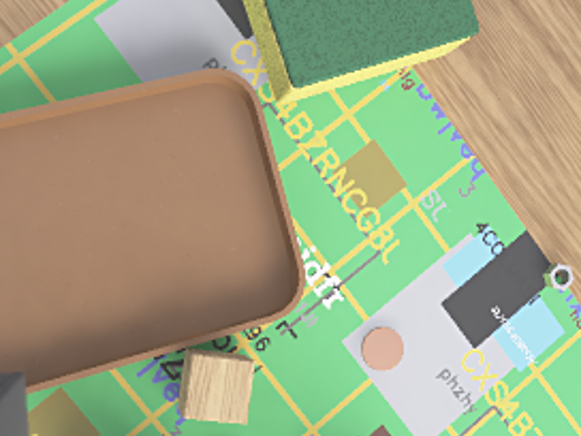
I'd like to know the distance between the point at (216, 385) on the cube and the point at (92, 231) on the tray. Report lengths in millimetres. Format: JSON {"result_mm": 94}
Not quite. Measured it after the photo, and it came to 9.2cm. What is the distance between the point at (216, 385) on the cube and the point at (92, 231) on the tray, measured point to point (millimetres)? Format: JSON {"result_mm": 92}
